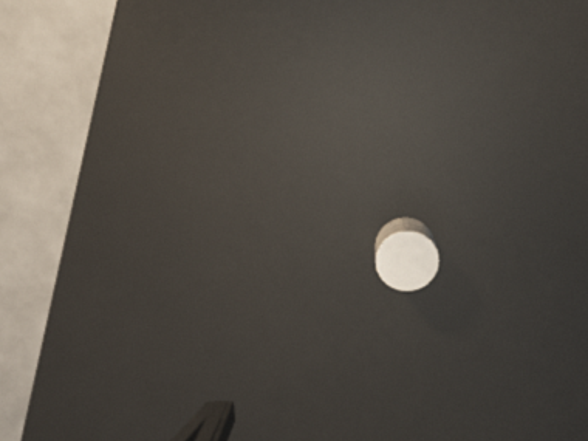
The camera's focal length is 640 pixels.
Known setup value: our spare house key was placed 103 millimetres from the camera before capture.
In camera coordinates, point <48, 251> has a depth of 1194 millimetres.
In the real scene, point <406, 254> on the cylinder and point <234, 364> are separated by 112 millimetres, point to point.
